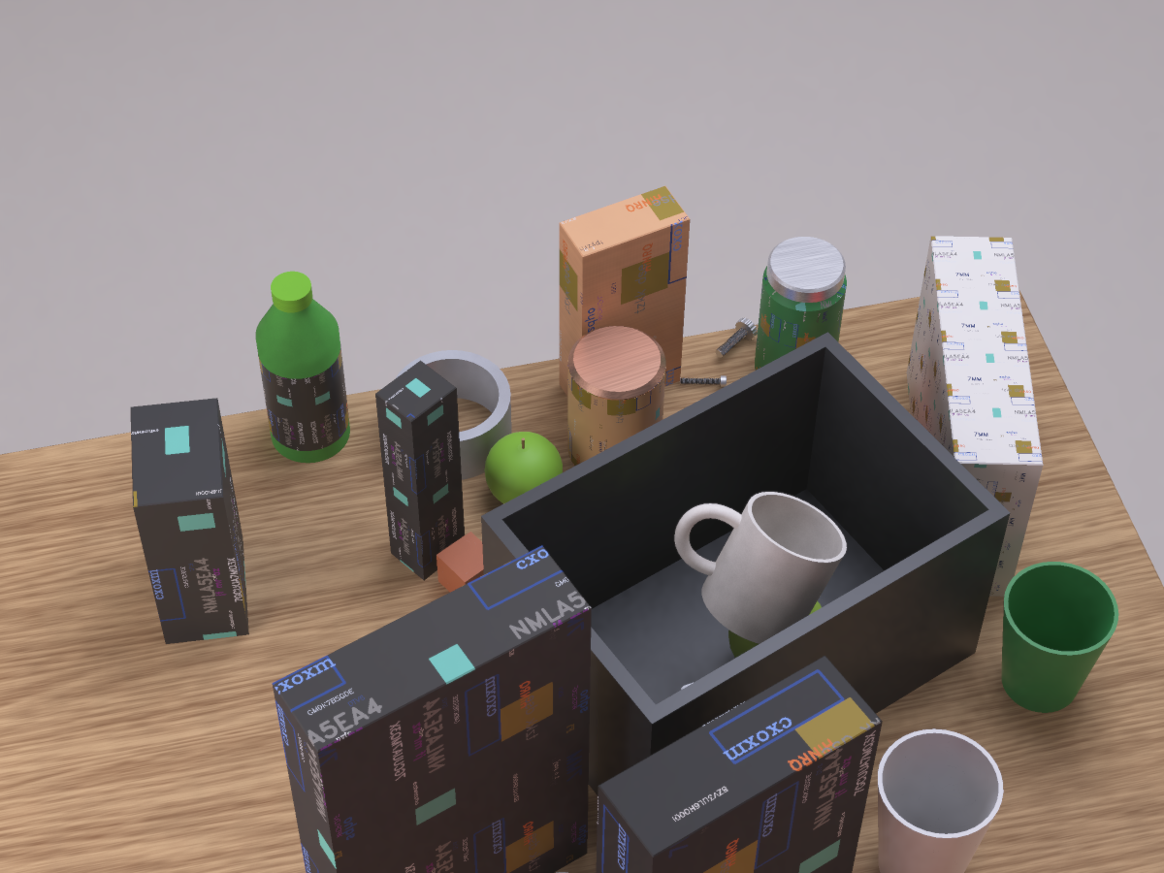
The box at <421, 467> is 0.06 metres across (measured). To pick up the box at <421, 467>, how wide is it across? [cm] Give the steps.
Real size = 6.0 cm (as stated)
There's nothing to calculate: the width is 6.0 cm.
